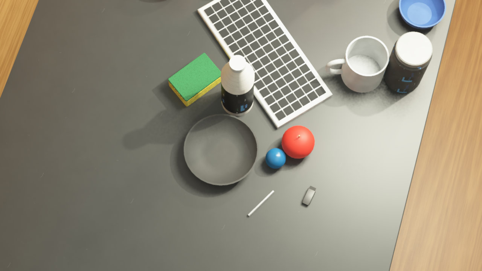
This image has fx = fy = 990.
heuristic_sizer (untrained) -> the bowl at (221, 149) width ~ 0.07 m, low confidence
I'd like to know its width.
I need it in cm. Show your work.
Depth: about 190.9 cm
Edges: (195, 123), (246, 175)
Span in pixels = sqrt((246 - 195)^2 + (175 - 123)^2) = 73 px
True span = depth * span in pixels / focal length = 190.9 * 73 / 990 = 14.1 cm
